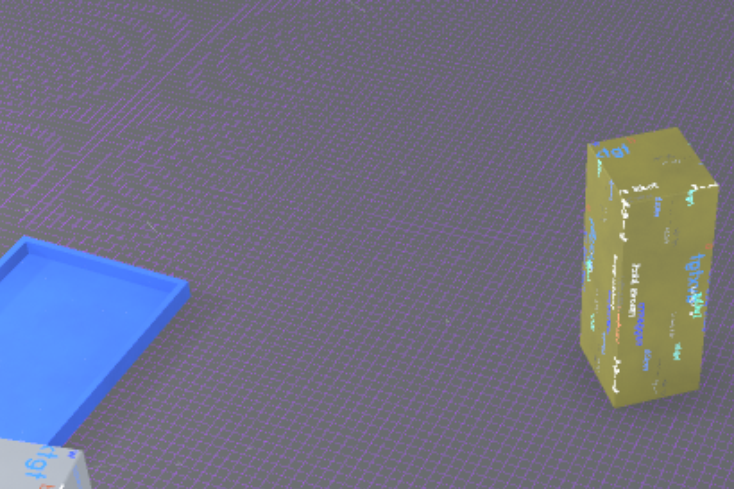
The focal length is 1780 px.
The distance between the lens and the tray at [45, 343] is 4.6 ft.
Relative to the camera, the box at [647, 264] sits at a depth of 4.1 ft.
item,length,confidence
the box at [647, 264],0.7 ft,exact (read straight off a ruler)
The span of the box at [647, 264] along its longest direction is 0.7 ft.
